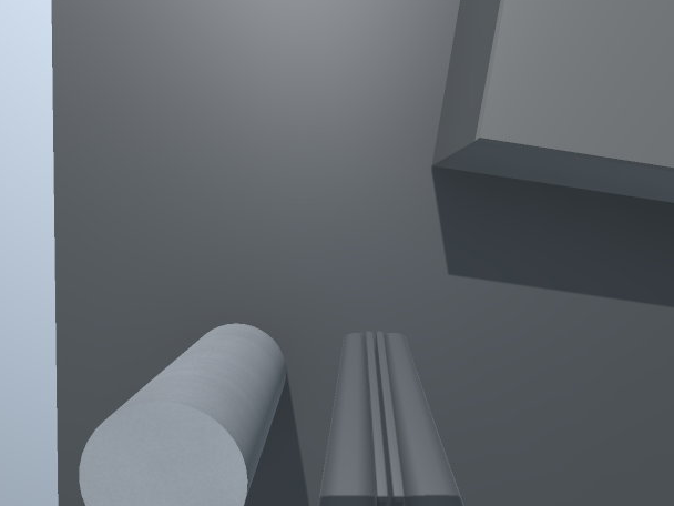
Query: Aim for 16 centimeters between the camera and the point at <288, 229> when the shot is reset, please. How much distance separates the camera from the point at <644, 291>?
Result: 13 centimeters.
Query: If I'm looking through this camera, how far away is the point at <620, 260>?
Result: I'd estimate 12.9 centimeters.
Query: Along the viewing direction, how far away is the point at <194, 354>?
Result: Maybe 10.4 centimeters.
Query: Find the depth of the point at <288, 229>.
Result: It's roughly 12.9 centimeters from the lens.
